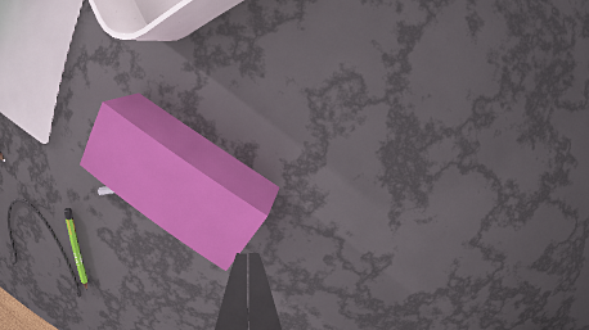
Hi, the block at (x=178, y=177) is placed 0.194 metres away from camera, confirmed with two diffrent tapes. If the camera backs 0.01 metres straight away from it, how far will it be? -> 0.204 metres
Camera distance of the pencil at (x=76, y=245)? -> 0.276 metres
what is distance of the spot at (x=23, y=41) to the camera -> 0.222 metres
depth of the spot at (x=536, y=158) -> 0.209 metres
